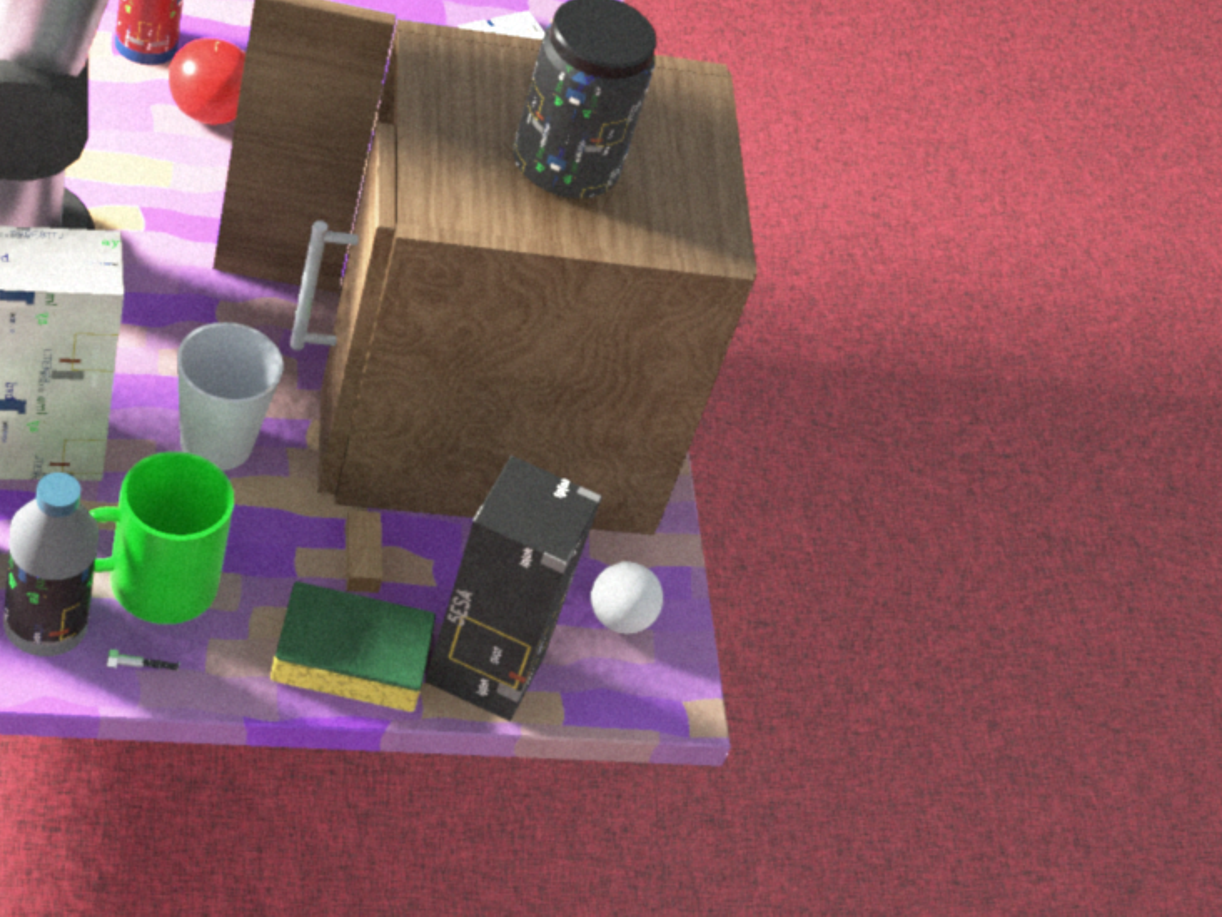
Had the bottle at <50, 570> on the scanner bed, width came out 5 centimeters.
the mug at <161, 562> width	7 centimeters
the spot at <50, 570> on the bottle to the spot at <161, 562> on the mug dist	8 centimeters
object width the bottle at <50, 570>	5 centimeters
